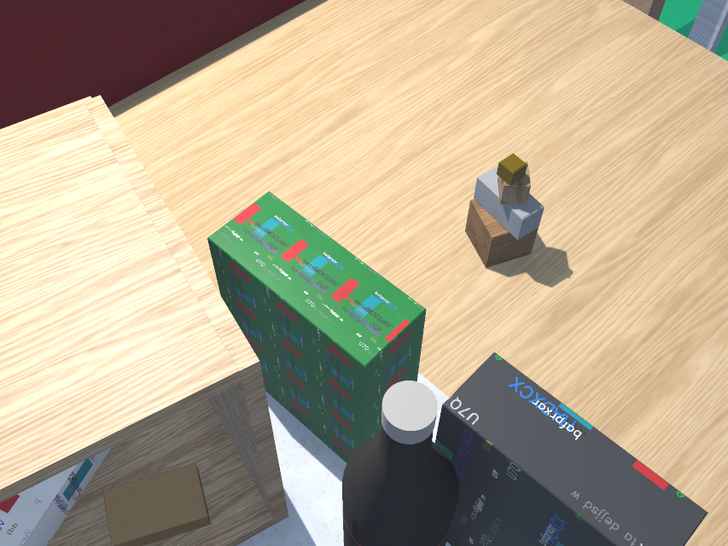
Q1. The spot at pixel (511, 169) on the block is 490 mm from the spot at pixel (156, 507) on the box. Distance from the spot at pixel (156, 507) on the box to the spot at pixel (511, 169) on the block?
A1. 490 mm

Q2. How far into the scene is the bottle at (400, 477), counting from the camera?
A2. 555 mm

